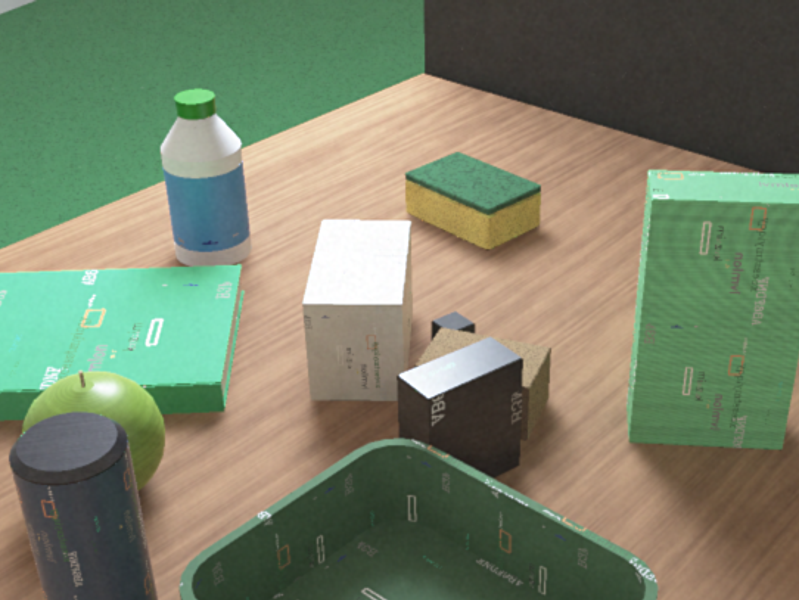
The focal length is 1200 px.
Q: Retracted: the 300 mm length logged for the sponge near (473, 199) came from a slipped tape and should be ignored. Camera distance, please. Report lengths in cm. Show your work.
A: True span ≈ 12.0 cm
Edges: (405, 173), (537, 226)
Span in the image = √((537 - 405)² + (226 - 173)²) = 142 px
Distance = focal length × true span / span in the image = 1200 × 12.0 / 142 = 101.4 cm
